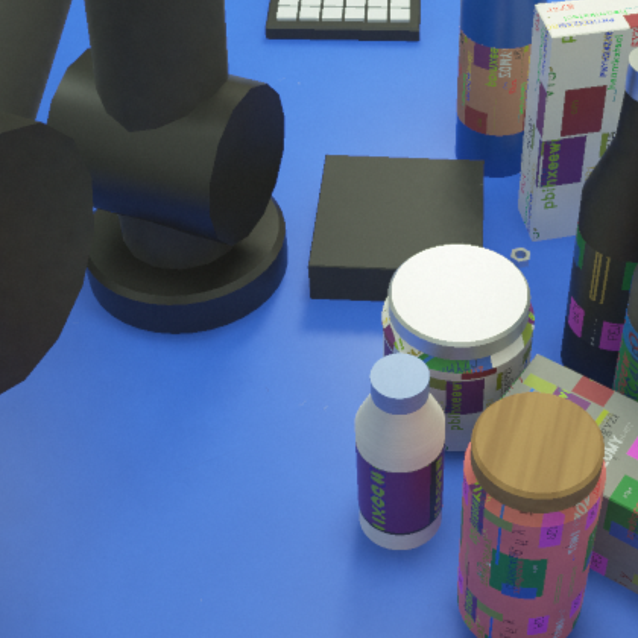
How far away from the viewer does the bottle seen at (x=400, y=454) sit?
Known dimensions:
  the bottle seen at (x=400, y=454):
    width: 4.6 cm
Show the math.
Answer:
True span = 4.6 cm (given)
Edge pixels: (356, 451), (444, 451)
Apparent span = 444 − 356 = 88 px
Focal length ≈ 1240 px
Distance from the camera = focal length × true span / apparent span = 1240 × 4.6 / 88 = 64.8 cm
